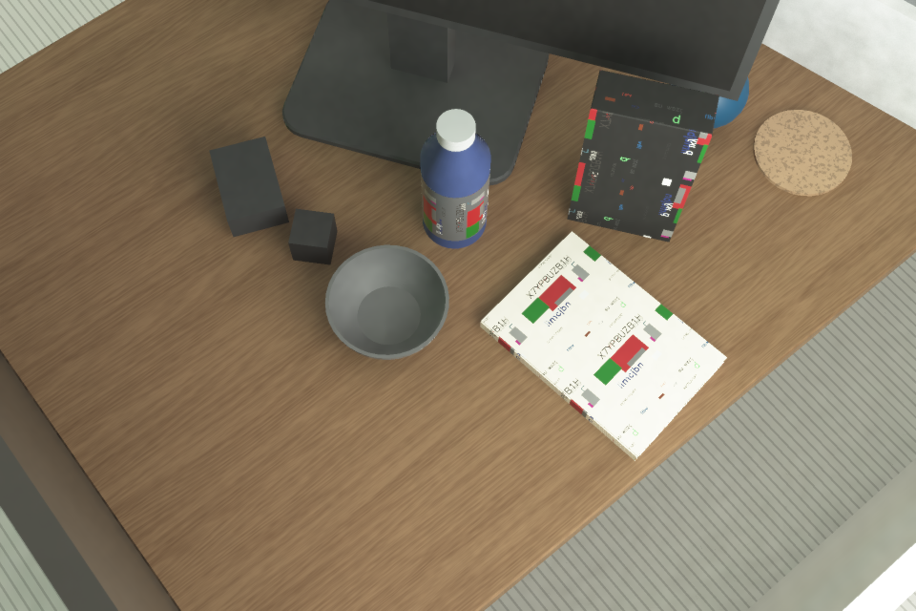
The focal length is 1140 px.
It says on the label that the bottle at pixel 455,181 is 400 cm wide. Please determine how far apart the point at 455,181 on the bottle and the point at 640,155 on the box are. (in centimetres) 14.6 cm
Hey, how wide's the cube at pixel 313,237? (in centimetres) 3.8 cm
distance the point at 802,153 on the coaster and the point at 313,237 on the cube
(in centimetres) 44.9 cm
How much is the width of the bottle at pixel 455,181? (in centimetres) Roughly 5.4 cm. The 400 cm figure must have the wrong number or unit.
